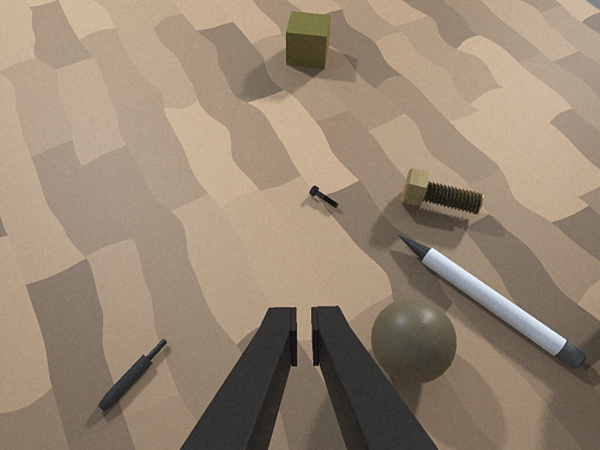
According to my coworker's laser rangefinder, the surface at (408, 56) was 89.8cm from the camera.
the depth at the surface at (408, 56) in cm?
89.8cm
